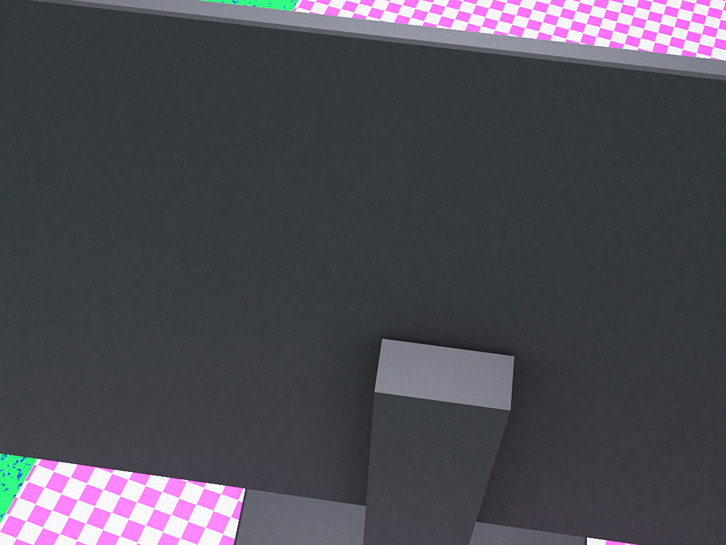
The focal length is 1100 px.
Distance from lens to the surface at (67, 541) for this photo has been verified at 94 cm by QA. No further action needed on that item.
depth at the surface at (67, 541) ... 94 cm.
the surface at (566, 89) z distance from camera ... 44 cm.
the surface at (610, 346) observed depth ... 60 cm.
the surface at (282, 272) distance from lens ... 58 cm.
